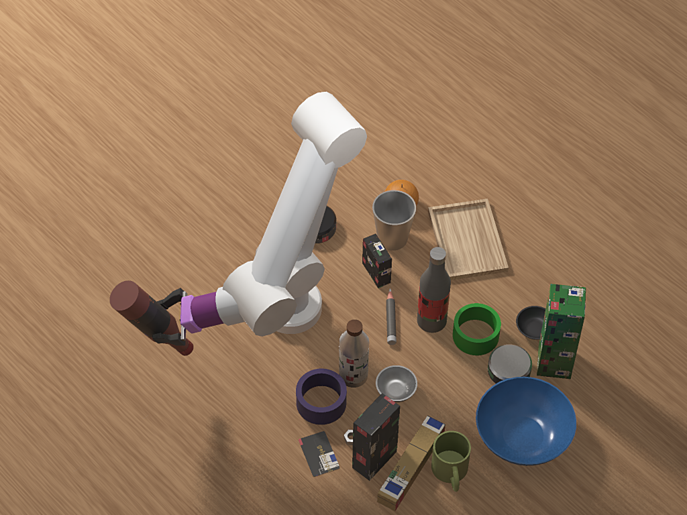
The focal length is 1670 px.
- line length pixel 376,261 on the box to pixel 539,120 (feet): 1.9
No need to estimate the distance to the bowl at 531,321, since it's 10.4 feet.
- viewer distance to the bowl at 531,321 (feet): 10.4
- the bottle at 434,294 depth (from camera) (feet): 10
